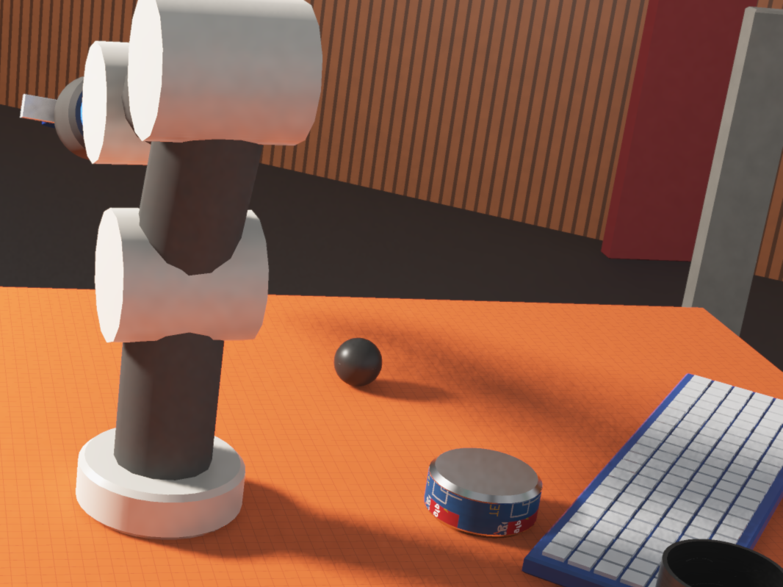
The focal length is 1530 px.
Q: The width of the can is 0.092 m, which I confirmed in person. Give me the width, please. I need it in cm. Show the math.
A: Real size ≈ 9.2 cm (from the question)
Answer: 9.2 cm
